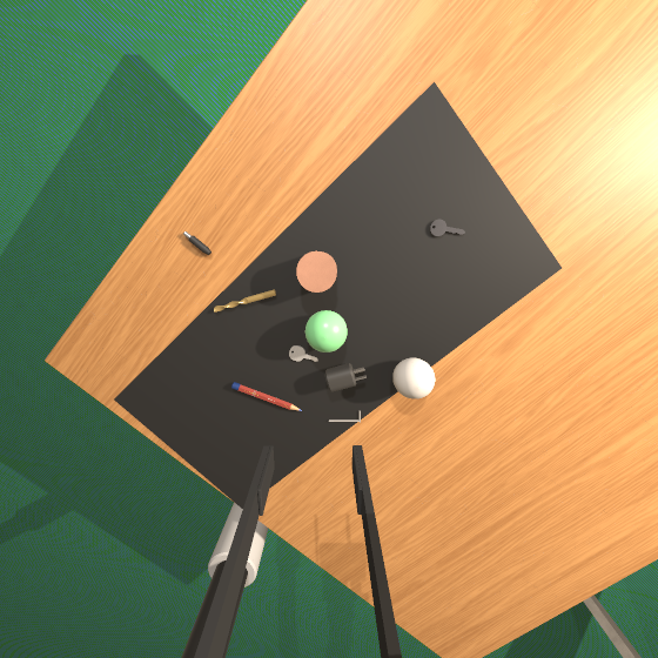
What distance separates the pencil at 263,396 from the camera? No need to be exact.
The depth is 17 inches.

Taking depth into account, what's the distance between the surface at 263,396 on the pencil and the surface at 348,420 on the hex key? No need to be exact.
Looks like 5 inches.

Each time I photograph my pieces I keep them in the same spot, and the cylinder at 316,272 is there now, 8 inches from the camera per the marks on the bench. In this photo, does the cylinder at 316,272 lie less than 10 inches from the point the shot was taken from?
Yes

